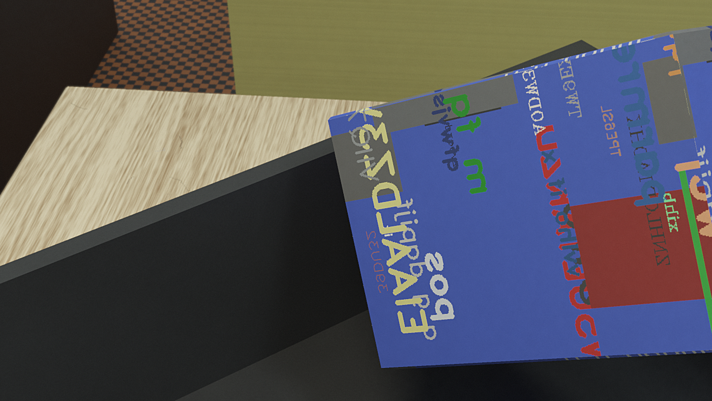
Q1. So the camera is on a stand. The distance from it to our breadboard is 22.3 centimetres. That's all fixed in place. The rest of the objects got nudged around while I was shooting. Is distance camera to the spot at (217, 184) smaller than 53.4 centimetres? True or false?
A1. true

